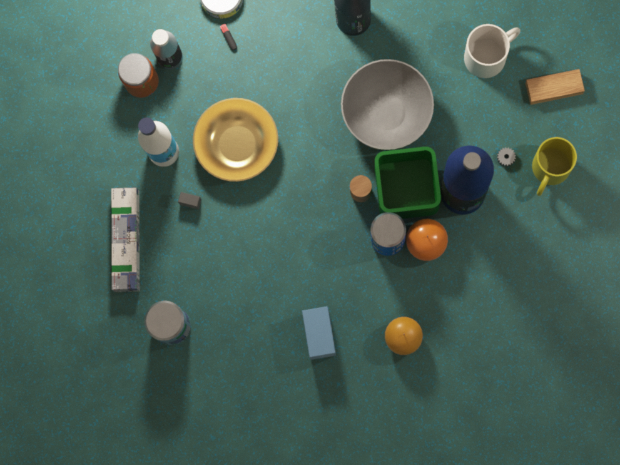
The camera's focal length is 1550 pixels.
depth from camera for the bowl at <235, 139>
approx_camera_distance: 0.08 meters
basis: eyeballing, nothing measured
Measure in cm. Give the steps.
True size ≈ 16.4 cm
Edges: (193, 139), (277, 139)
Size in pixels = 277 − 193 = 84 px
Depth = focal length × true size ÷ size in pixels = 1550 × 16.4 ÷ 84 = 302.6 cm
